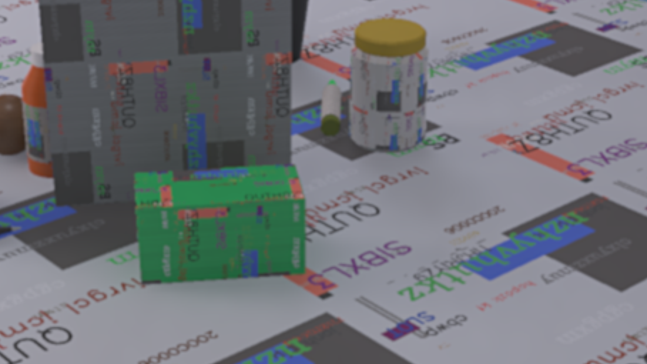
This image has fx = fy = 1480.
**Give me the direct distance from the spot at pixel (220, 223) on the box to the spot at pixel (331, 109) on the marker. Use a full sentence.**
As the crow flies, the spot at pixel (220, 223) on the box to the spot at pixel (331, 109) on the marker is 12.2 inches.

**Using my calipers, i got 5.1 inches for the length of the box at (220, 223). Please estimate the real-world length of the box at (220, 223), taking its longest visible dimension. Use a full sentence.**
The overall length of the box at (220, 223) works out to 5.1 inches.

